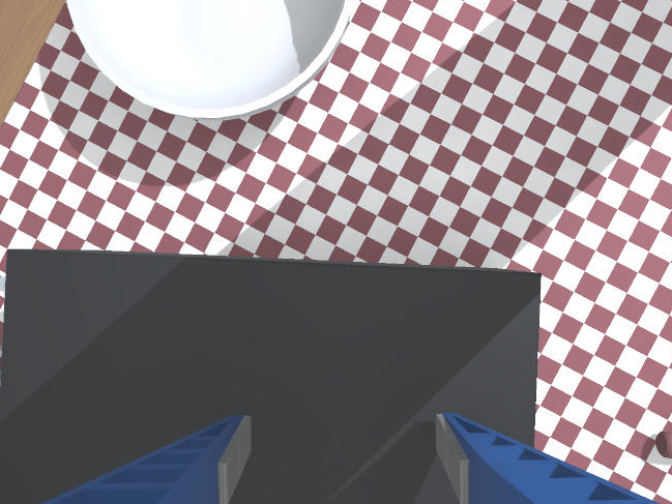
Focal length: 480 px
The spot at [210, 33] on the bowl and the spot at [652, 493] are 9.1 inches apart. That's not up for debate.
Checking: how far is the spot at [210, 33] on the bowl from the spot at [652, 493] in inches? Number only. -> 9.1
